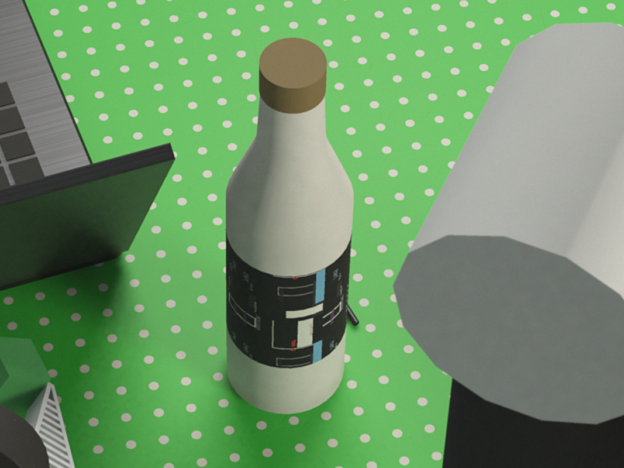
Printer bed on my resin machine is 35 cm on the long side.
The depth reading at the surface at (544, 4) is 145.8 cm.
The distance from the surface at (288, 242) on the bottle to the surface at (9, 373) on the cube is 14.1 cm.
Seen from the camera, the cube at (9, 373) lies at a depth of 116.1 cm.
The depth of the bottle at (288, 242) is 117.1 cm.
